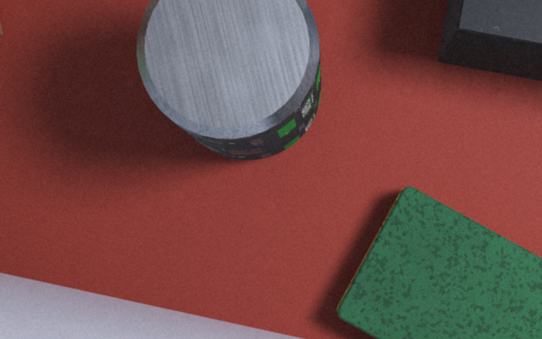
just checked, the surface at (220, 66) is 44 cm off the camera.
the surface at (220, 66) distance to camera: 44 cm.
